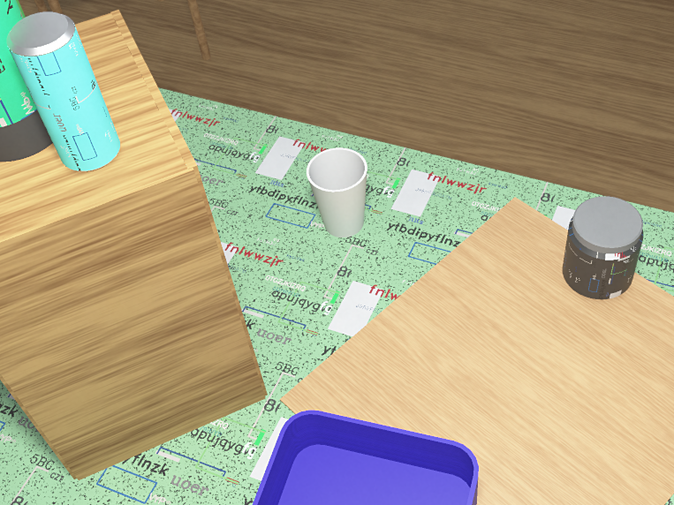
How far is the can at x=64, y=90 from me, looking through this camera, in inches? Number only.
28.7

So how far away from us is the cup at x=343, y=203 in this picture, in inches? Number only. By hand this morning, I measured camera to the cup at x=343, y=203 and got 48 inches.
48

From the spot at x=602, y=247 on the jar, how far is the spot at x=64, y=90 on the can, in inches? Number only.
25.8

